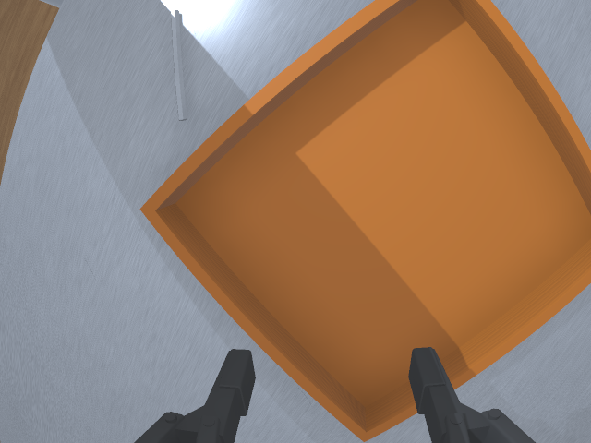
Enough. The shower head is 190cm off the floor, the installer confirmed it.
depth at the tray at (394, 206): 20.9cm.
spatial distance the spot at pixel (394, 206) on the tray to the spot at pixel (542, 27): 15.9cm.
